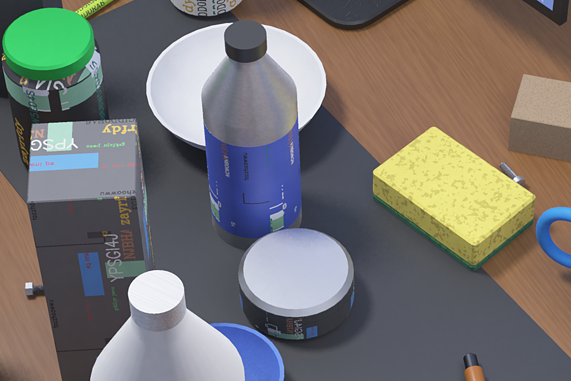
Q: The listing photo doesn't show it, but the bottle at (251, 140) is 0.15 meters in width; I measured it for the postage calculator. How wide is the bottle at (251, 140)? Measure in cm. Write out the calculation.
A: Physical size ≈ 15.0 cm (your figure)
Answer: 15.0 cm
